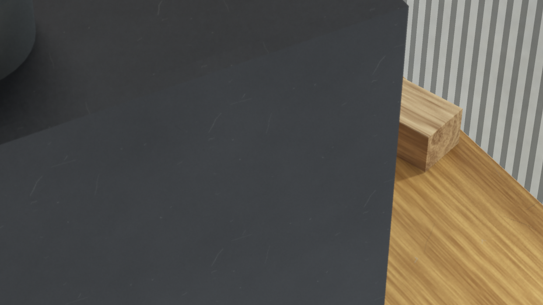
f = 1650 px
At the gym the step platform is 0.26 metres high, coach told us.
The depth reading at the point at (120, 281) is 0.832 metres.
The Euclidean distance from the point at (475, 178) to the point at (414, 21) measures 0.74 metres.
